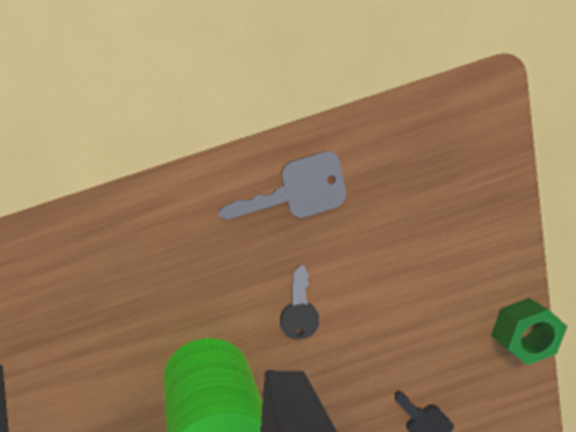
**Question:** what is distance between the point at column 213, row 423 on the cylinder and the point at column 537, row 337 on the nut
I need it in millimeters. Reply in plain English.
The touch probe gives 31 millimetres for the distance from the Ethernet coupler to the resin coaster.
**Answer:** Straight-line distance, the point at column 213, row 423 on the cylinder to the point at column 537, row 337 on the nut: 173 millimetres.

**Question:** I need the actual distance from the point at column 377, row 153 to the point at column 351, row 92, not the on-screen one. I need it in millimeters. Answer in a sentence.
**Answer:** A straight line from the point at column 377, row 153 to the point at column 351, row 92 would be 29 millimetres long.

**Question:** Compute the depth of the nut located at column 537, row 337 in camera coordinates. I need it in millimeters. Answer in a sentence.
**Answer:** The nut located at column 537, row 337 sits 282 millimetres from the camera.

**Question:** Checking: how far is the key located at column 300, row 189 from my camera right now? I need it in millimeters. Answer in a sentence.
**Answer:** The depth of the key located at column 300, row 189 is 232 millimetres.

